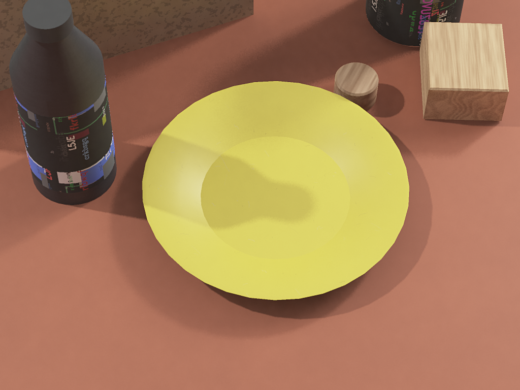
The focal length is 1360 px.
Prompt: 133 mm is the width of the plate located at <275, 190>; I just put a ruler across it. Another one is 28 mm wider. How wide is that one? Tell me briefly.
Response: That would be 161 mm.

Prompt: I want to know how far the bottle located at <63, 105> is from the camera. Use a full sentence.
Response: The z-distance from the camera to the bottle located at <63, 105> is 623 mm.

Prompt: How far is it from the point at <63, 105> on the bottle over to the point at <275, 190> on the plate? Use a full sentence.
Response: A string stretched from the point at <63, 105> on the bottle to the point at <275, 190> on the plate would measure 126 mm.

